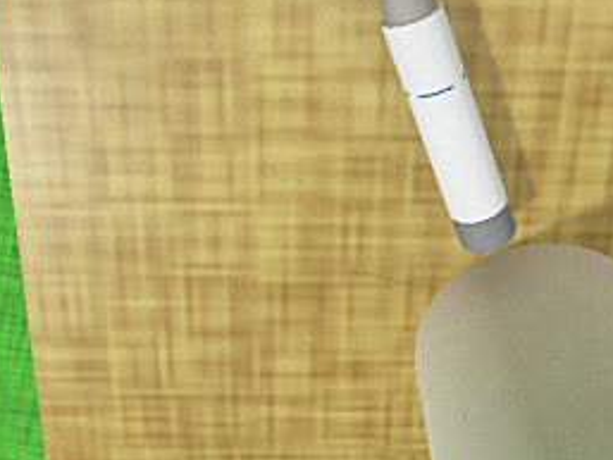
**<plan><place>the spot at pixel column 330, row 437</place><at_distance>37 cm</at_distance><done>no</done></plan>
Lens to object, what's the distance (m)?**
~0.307 metres

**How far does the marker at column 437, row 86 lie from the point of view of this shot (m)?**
~0.228 metres

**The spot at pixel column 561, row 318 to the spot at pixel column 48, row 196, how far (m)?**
~0.143 metres

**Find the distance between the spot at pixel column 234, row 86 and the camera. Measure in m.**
~0.246 metres

